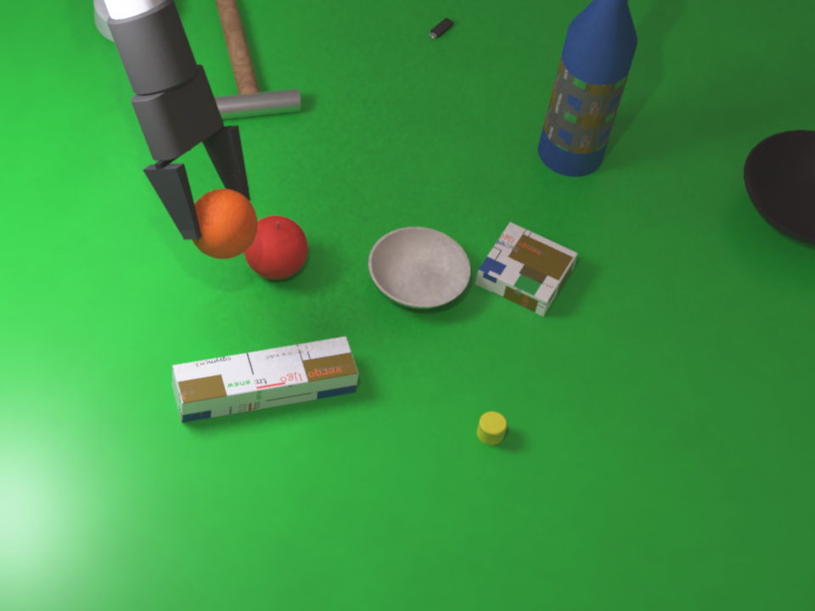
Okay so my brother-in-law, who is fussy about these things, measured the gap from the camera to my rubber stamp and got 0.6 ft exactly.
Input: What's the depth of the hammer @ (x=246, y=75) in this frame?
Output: 6.9 ft
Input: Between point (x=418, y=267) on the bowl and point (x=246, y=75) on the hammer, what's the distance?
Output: 1.1 ft
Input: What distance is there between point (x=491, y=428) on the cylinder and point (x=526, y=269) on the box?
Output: 0.7 ft
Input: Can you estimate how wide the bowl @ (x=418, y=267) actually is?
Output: 0.4 ft
